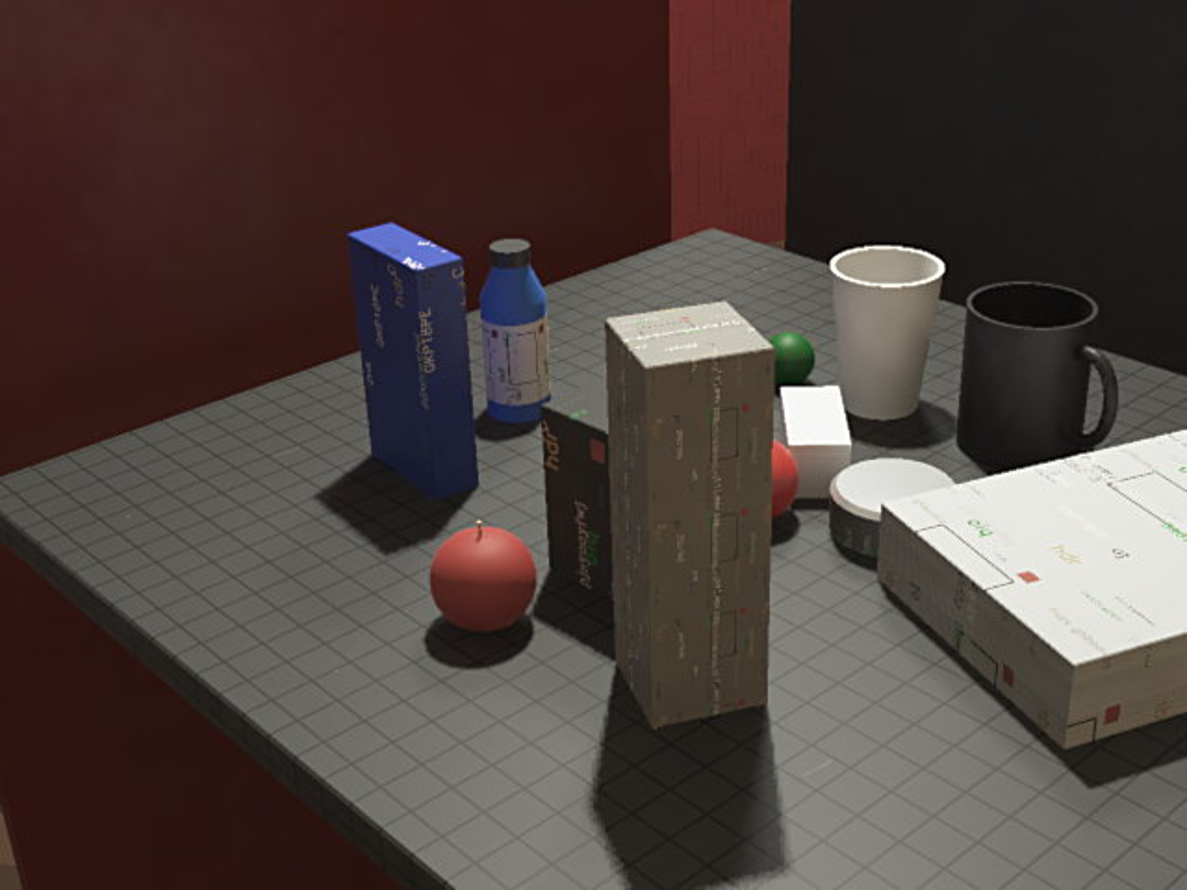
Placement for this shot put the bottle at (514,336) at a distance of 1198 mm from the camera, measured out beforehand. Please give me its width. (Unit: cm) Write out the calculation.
Distance ≈ 119.8 cm (as stated)
Edges: (483, 332), (546, 329)
Apparent size = √((546 − 483)² + (332 − 329)²) = 63 px
Focal length ≈ 1580 px
True size = distance × apparent size ÷ focal length = 119.8 × 63 ÷ 1580 = 4.8 cm
